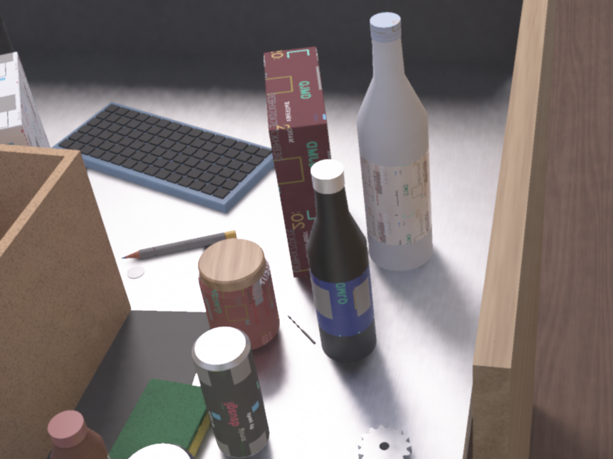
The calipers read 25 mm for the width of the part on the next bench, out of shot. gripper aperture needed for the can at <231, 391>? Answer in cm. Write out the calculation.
Depth ≈ 89.3 cm
Edges: (204, 398), (259, 386)
Size in pixels = sqrt((259 - 204)^2 + (398 - 386)^2) = 56 px
Focal length ≈ 980 px
True size = depth * size in pixels / focal length = 89.3 * 56 / 980 = 5.1 cm
